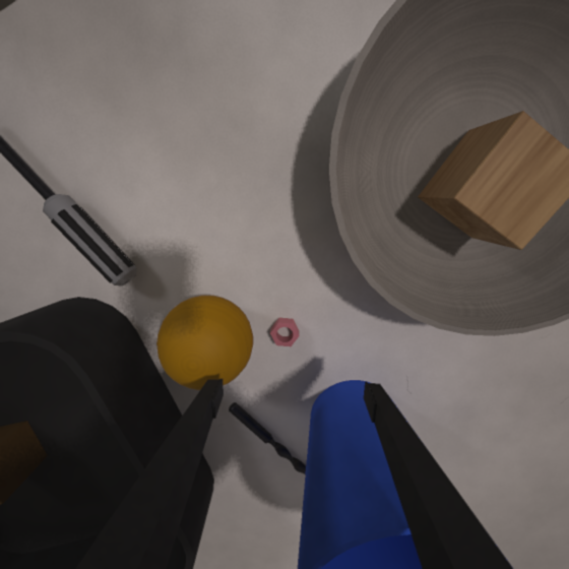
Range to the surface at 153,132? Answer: 173 millimeters
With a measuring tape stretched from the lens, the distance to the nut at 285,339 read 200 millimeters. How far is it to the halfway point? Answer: 100 millimeters
